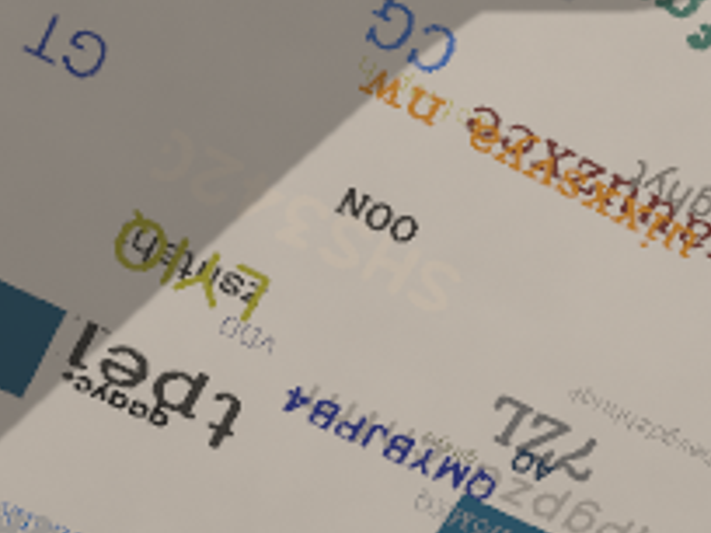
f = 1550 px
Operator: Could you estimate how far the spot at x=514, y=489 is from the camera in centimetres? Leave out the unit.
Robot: 37.9
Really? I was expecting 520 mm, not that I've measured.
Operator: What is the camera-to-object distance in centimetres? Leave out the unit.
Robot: 37.9
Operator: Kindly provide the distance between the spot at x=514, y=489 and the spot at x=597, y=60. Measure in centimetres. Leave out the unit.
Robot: 11.3
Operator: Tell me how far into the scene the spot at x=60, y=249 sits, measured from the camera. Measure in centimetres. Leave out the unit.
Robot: 35.9
